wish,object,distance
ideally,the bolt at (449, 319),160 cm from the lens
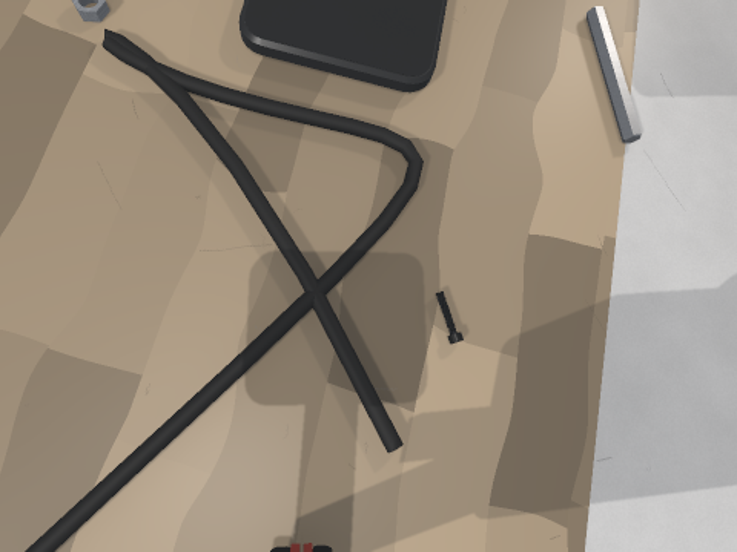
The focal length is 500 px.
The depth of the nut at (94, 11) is 17 cm.
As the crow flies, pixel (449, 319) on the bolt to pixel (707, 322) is 10 cm.
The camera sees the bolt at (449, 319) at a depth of 16 cm.
